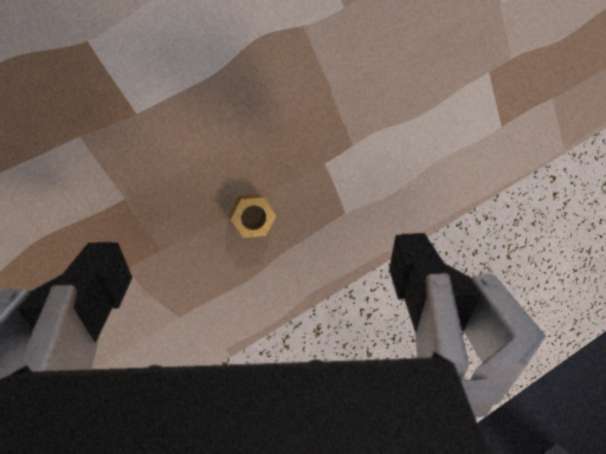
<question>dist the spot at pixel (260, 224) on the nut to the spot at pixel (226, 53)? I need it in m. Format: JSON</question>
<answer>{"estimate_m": 0.08}</answer>
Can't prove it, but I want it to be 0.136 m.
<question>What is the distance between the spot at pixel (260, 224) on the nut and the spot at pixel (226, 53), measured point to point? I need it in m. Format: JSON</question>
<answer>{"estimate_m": 0.08}</answer>
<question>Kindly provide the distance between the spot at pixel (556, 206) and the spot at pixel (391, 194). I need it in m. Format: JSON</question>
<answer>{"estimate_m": 0.127}</answer>
